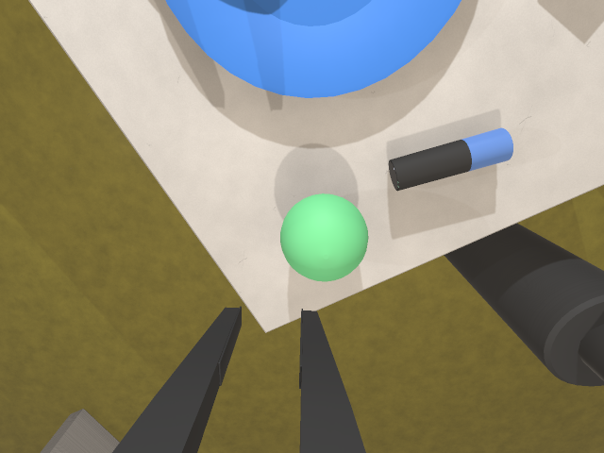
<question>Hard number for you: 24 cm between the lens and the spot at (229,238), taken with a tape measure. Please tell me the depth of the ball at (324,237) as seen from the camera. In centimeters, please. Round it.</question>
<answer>18 cm</answer>
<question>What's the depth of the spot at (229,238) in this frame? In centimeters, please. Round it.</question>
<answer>24 cm</answer>
